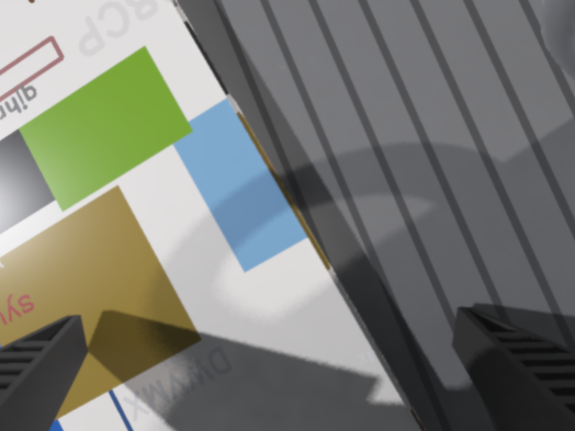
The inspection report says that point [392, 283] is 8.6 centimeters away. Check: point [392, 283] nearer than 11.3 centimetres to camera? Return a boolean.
True

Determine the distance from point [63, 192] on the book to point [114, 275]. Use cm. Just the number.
2.1

